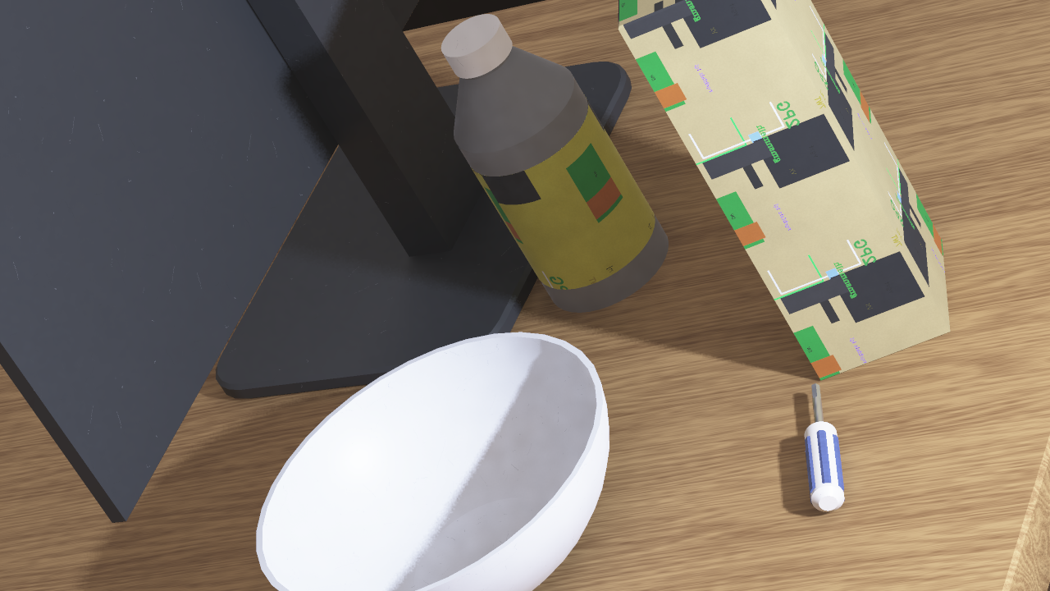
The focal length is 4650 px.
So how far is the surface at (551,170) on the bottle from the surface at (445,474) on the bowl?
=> 0.15 metres
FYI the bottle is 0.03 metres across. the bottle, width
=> 0.03 metres
